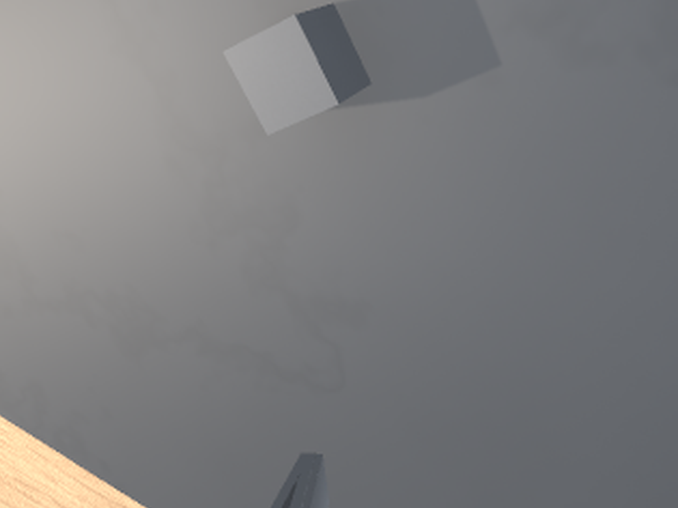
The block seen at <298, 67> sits 14.7 cm from the camera.
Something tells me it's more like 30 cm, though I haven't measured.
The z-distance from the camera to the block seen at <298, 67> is 14.7 cm.
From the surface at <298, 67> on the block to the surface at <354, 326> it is 7.7 cm.
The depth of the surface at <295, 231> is 18.9 cm.
